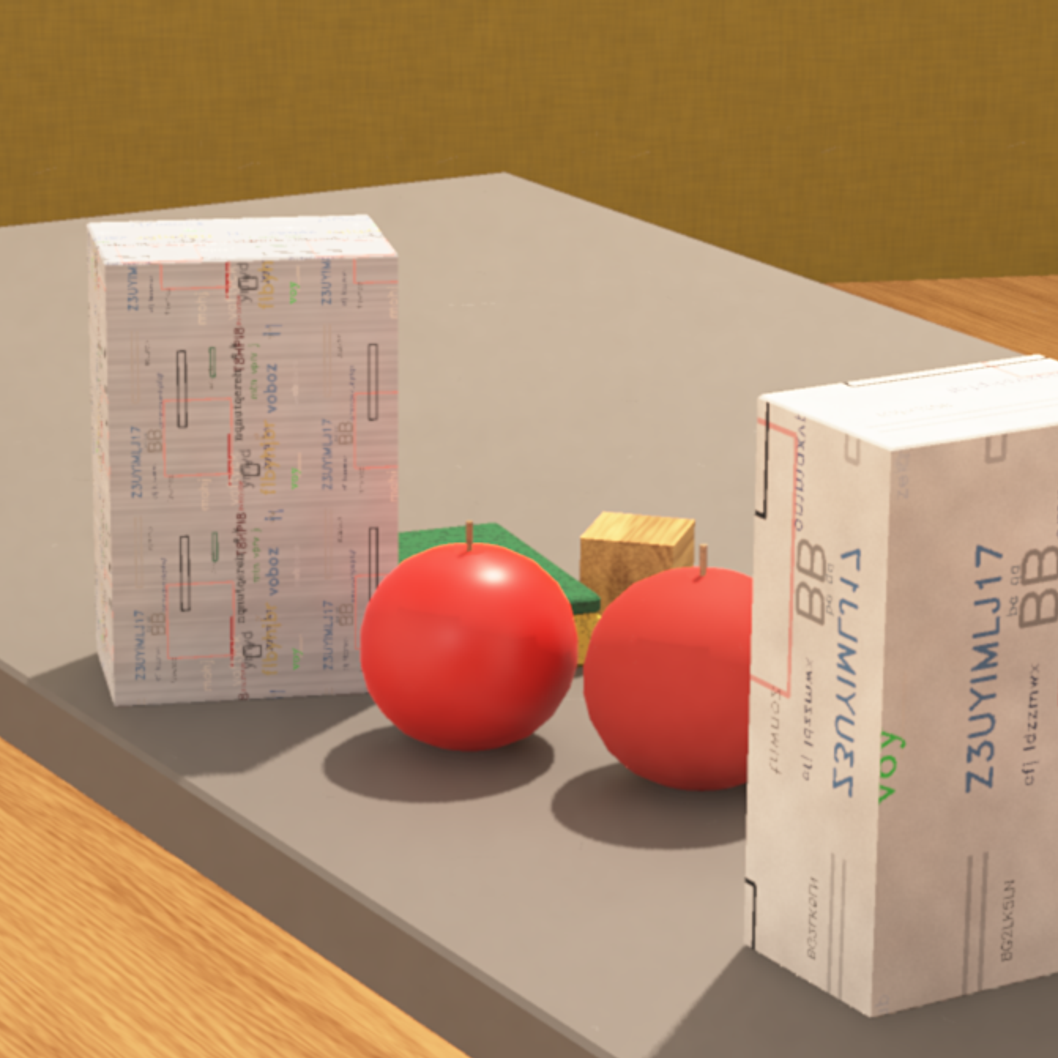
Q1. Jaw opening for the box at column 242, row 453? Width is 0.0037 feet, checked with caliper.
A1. About 0.3 feet, going by the photo. Is 0.0037 feet a typo?

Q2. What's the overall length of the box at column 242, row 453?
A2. 0.5 feet

